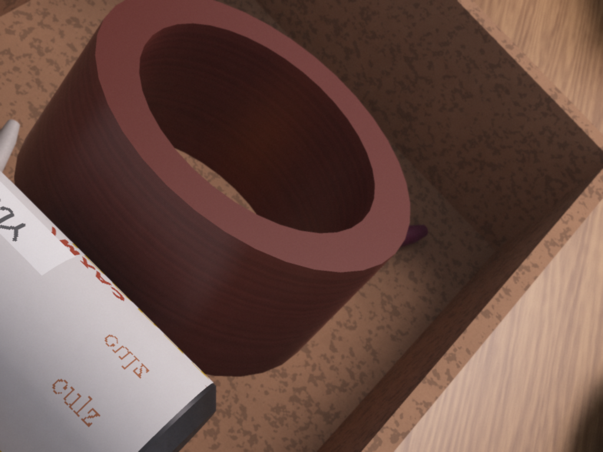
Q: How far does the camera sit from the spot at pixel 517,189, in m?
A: 0.468
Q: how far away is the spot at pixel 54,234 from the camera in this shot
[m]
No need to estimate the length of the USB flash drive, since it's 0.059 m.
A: 0.282
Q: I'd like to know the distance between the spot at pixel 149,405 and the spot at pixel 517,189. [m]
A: 0.242
